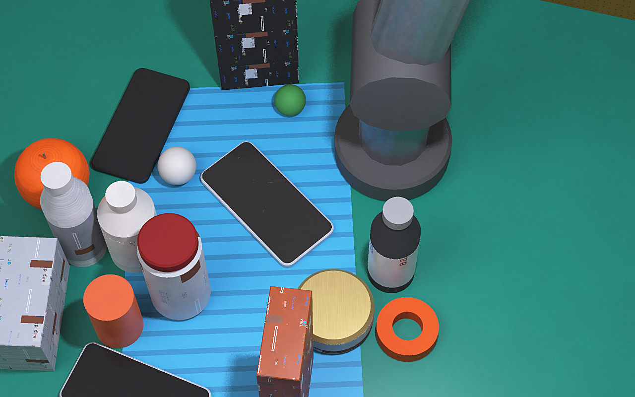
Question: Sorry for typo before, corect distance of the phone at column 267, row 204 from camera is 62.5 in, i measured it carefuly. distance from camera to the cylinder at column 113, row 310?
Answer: about 56.4 in

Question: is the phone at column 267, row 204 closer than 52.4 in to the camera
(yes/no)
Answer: no

